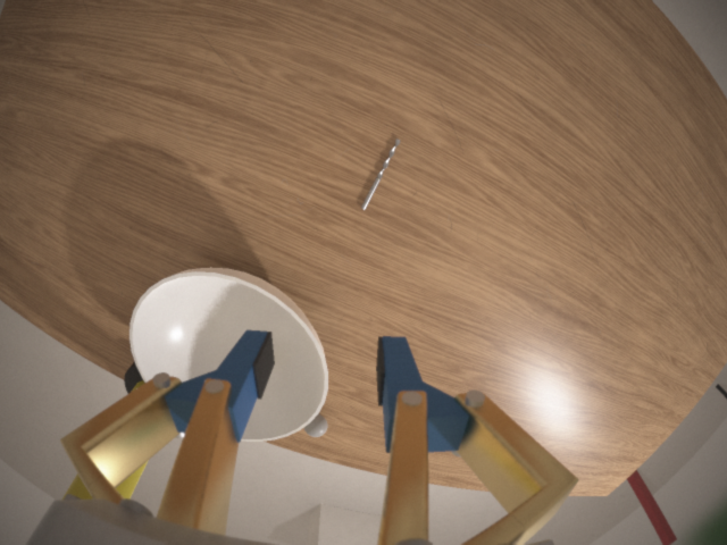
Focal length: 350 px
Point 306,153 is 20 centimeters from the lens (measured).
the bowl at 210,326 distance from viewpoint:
24.3 centimeters
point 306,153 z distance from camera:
20 centimeters
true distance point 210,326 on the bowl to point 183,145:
13.2 centimeters
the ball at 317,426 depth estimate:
26.5 centimeters
